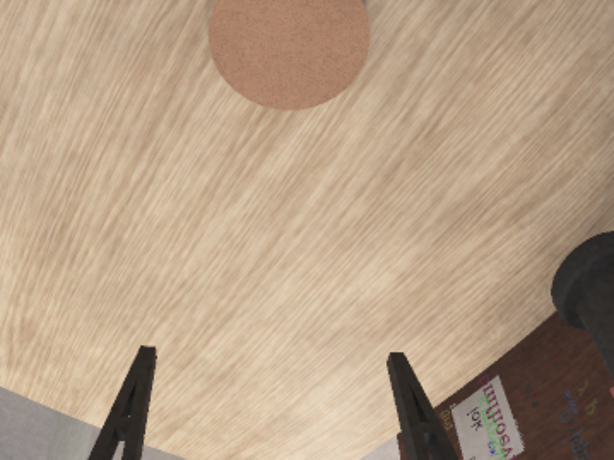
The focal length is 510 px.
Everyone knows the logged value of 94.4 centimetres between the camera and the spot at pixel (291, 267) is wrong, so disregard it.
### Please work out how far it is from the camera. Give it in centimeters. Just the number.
35.4

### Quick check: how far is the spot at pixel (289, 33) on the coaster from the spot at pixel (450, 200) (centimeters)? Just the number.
15.1

